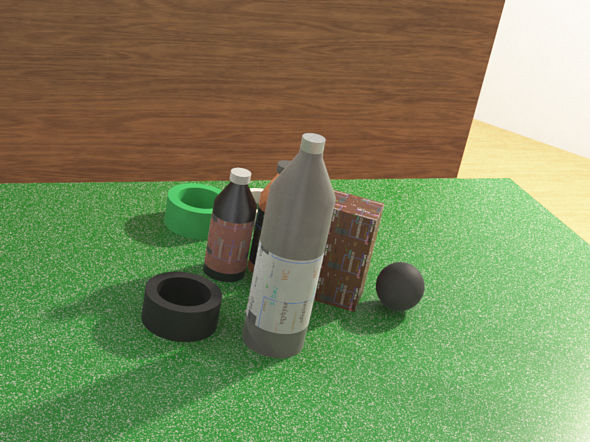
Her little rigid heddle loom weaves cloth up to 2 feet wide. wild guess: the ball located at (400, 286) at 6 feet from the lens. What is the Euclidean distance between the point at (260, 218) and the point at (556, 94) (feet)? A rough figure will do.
11
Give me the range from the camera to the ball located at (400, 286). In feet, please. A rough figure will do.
5
